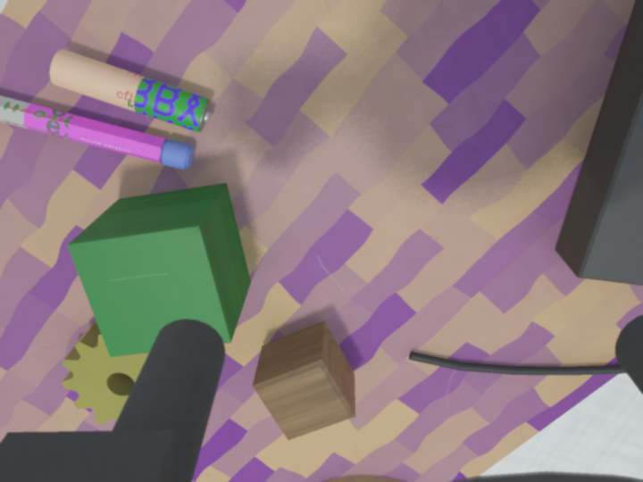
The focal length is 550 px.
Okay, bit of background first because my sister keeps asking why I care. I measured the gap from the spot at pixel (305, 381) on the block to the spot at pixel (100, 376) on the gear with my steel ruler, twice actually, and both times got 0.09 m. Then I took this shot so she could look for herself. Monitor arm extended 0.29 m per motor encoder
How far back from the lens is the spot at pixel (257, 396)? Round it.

0.25 m

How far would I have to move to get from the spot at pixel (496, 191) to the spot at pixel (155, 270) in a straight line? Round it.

0.13 m

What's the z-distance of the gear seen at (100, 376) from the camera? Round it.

0.23 m

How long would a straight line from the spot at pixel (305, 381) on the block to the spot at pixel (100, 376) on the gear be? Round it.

0.09 m

